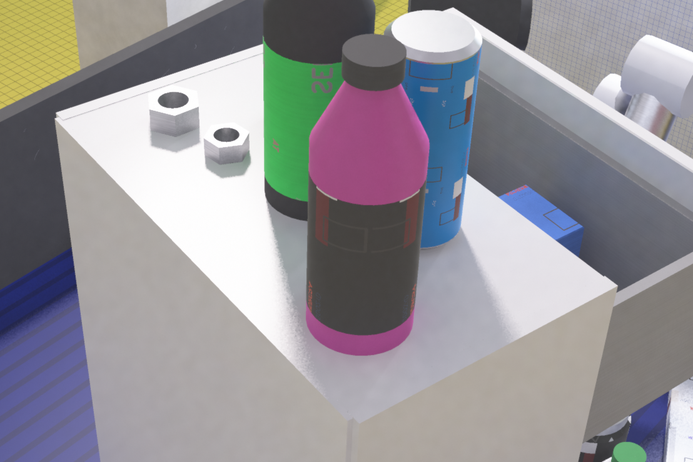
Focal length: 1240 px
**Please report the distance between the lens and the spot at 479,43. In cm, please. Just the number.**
66.2

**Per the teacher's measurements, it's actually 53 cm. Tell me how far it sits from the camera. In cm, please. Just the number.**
53

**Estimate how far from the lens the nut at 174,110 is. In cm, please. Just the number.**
64.6

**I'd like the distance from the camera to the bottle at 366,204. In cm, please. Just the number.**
47.8

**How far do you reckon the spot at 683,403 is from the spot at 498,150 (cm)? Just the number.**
38.3

